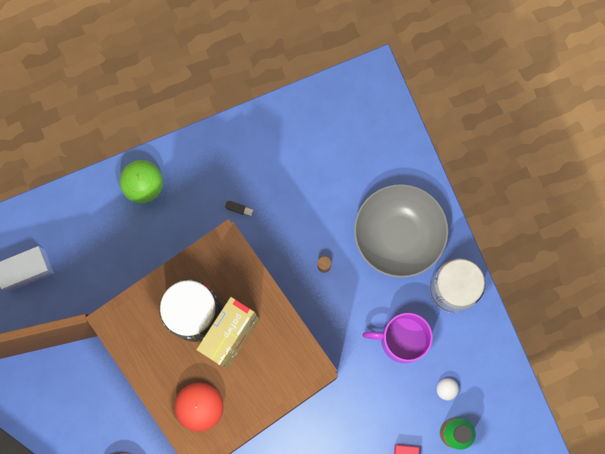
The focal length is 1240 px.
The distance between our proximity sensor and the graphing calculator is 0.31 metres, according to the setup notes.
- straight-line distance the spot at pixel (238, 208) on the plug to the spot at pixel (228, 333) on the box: 0.52 metres
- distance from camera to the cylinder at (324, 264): 2.23 metres
